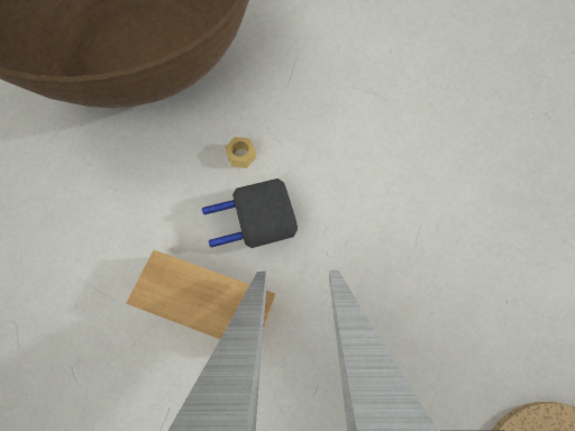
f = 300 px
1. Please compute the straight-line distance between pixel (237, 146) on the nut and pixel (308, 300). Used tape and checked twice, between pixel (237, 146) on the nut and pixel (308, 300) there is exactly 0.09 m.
0.09 m
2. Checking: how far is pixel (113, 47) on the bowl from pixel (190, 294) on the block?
0.164 m
